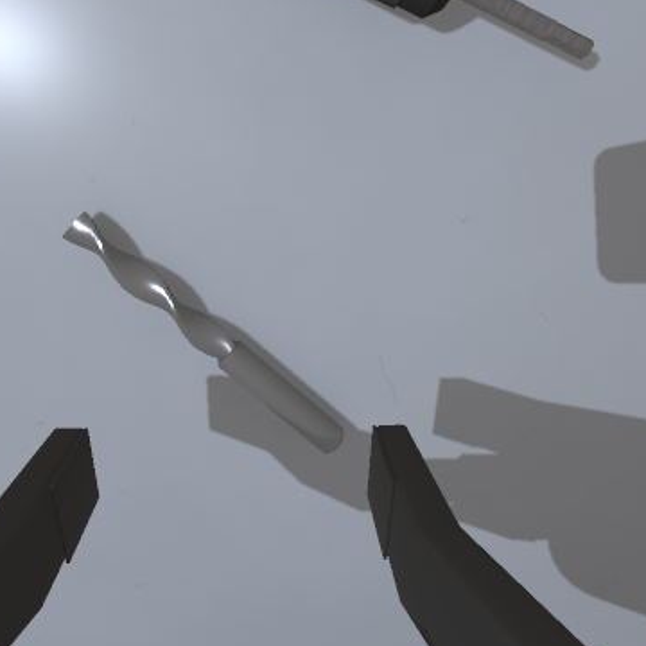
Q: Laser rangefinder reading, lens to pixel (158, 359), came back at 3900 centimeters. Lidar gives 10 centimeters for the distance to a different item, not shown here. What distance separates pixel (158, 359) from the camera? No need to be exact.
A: About 15 centimeters, going by the photo. Is 3900 centimeters a typo?
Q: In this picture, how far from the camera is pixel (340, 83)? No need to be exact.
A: 12 centimeters.
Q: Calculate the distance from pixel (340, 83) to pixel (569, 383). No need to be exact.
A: 11 centimeters.
